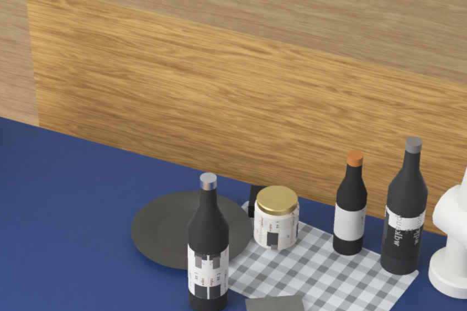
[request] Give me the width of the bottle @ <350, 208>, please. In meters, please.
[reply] about 0.06 metres
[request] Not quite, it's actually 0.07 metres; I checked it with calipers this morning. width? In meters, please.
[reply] 0.07 metres
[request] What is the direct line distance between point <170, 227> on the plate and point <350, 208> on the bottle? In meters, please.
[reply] about 0.45 metres
